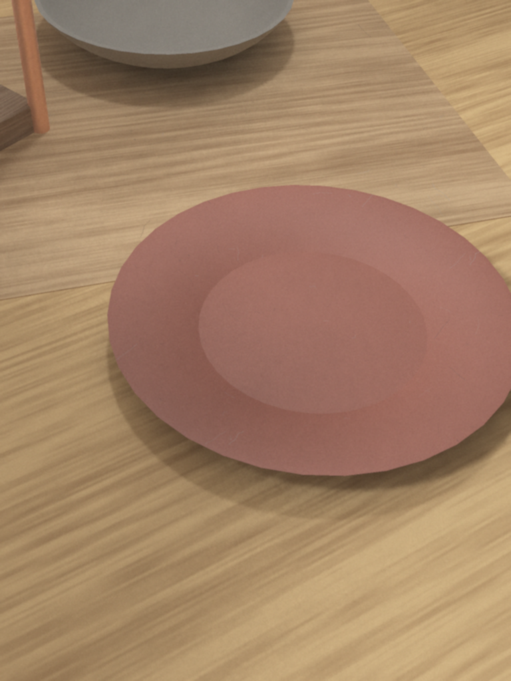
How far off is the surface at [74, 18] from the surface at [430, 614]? It comes to 43.1 centimetres.
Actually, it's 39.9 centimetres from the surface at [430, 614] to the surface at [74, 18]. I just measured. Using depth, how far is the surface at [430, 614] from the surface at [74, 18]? It comes to 39.9 centimetres.
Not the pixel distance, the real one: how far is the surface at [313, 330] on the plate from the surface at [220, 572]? 11.4 centimetres
